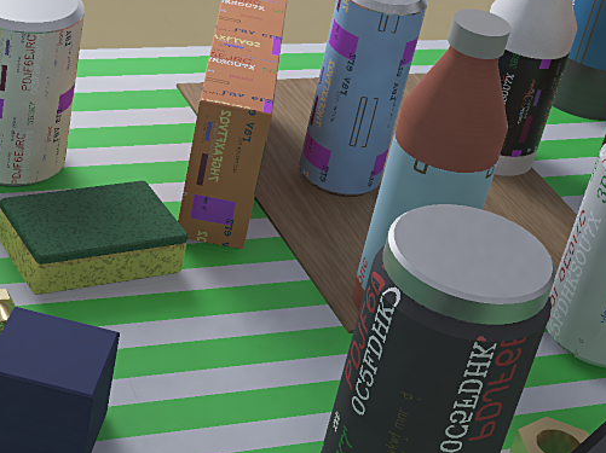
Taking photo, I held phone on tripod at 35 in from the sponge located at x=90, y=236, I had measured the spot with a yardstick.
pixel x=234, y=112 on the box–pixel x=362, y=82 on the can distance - 4.2 in
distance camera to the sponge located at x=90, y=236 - 35 in
